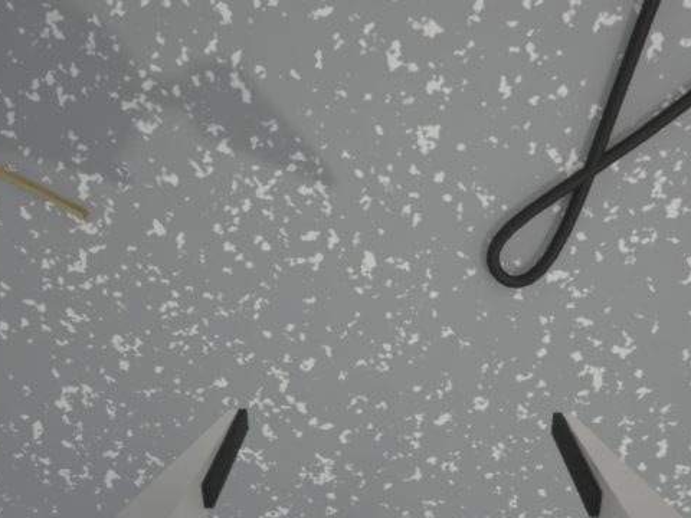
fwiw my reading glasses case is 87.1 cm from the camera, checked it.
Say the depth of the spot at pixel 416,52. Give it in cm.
20.6 cm
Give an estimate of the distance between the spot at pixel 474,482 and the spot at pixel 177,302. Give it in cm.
17.3 cm
